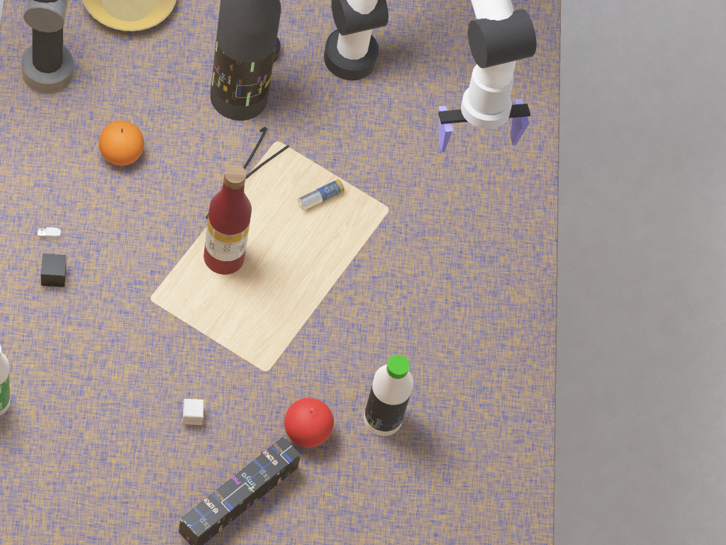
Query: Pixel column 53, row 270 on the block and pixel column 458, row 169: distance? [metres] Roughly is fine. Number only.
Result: 0.6
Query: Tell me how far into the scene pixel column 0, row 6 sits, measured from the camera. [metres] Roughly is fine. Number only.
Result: 4.5
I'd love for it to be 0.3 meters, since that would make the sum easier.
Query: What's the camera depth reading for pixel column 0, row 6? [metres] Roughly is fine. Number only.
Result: 4.5
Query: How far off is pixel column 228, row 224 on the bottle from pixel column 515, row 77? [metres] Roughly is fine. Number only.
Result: 0.6
